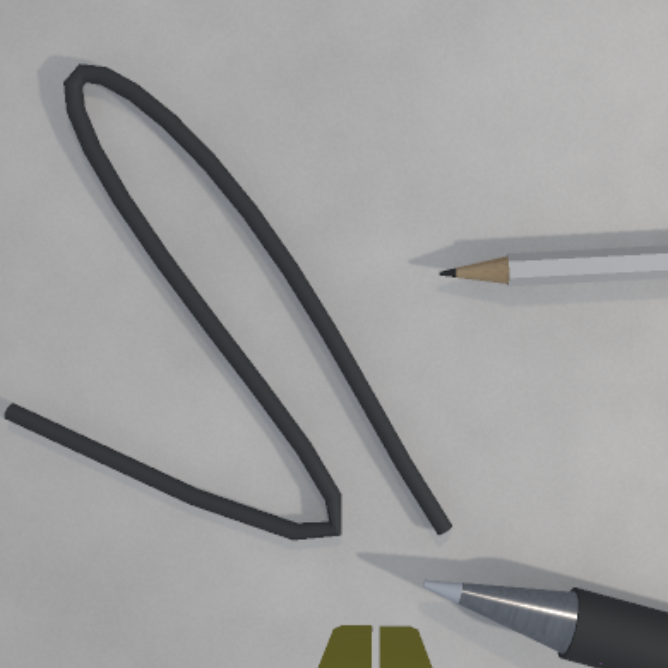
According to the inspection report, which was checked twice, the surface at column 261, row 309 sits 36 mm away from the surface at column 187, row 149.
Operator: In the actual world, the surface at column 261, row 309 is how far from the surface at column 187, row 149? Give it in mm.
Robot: 36 mm
